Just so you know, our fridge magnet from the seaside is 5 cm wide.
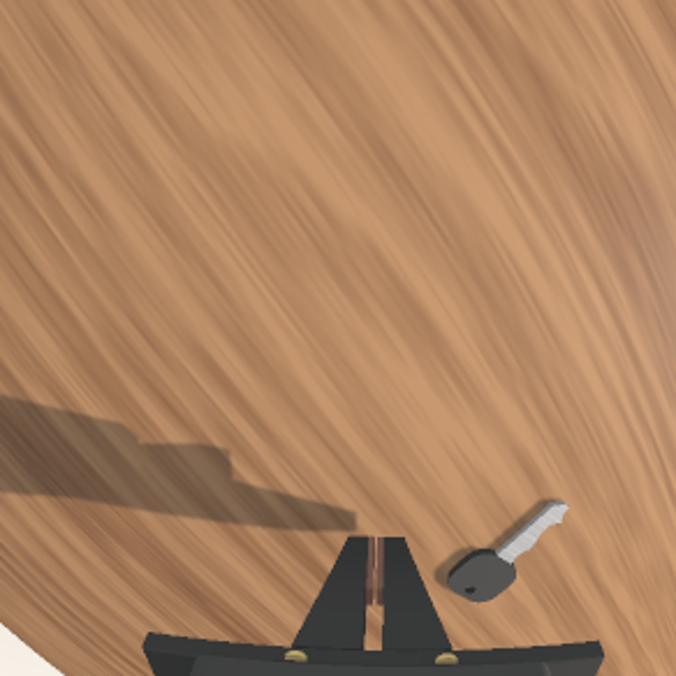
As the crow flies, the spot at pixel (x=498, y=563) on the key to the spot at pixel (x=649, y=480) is 6 cm.
